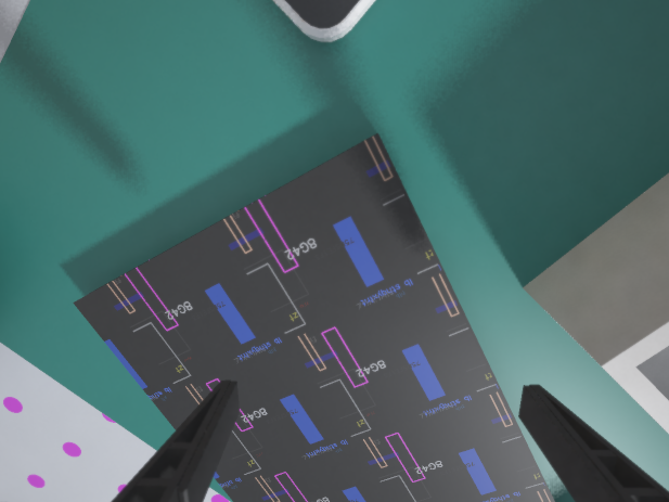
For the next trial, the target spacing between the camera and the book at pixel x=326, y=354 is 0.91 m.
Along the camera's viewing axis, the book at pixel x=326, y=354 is 0.137 m out.
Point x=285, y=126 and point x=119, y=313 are 0.096 m apart.
